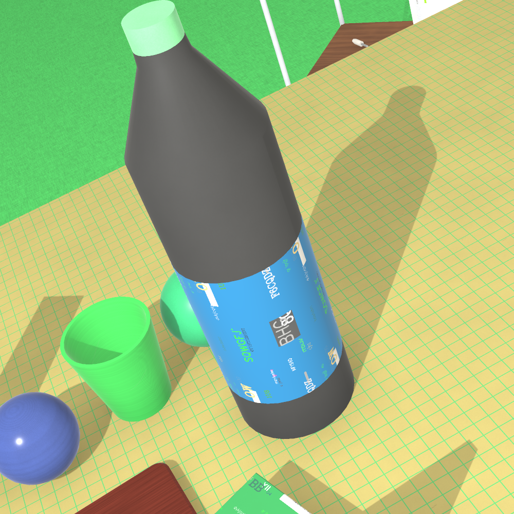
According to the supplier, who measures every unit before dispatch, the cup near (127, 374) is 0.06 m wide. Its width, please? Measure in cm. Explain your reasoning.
Real size = 6.0 cm (from the question)
There's nothing to calculate: the width is 6.0 cm.
